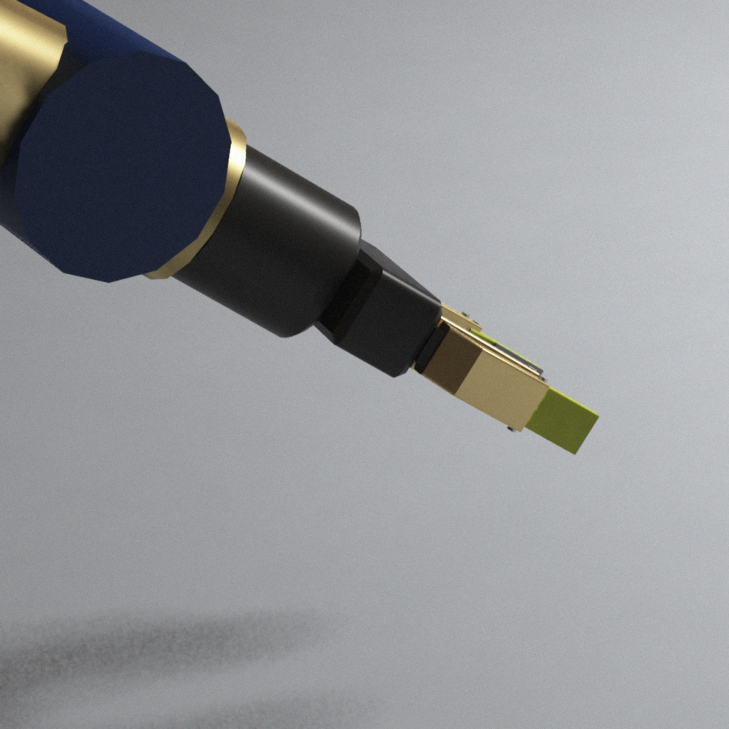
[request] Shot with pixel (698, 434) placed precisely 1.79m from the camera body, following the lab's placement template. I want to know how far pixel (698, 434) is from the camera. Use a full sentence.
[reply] Pixel (698, 434) is at a depth of 1.79m.
